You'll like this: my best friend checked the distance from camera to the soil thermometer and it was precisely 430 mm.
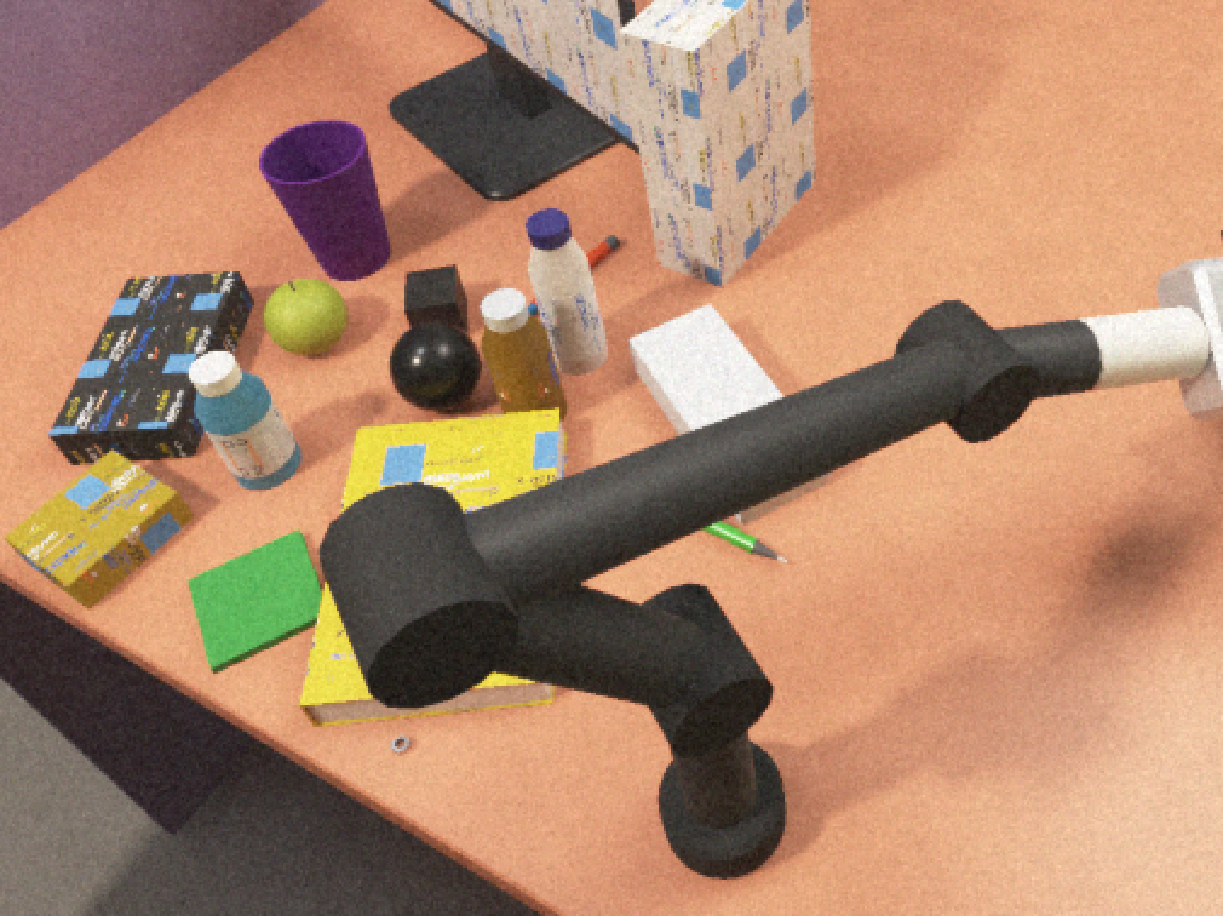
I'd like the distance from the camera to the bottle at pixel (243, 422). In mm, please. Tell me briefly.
Somewhere near 805 mm.
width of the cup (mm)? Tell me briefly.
About 76 mm across.
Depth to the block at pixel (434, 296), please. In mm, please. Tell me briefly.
The depth is 924 mm.
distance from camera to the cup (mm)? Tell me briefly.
I'd estimate 934 mm.
